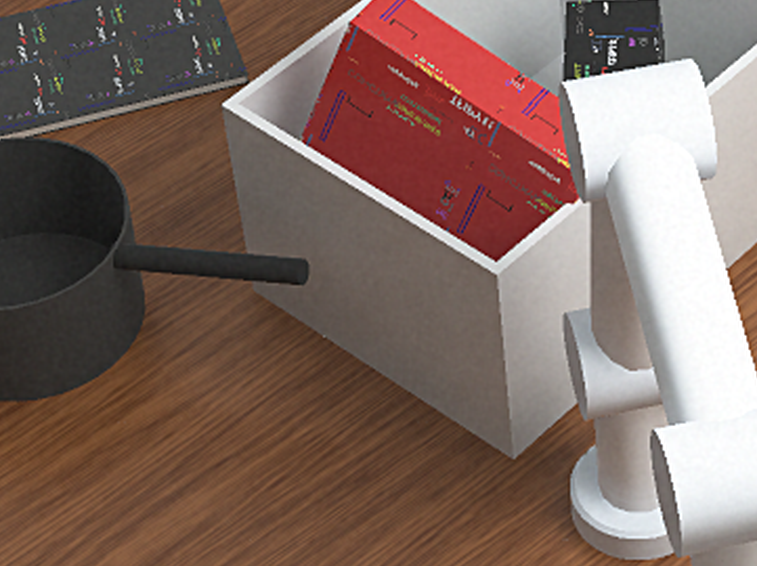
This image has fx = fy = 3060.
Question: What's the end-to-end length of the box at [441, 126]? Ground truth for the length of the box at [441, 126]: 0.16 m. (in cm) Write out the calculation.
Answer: Real span = 16.0 cm, as given
So the length is 16.0 cm.
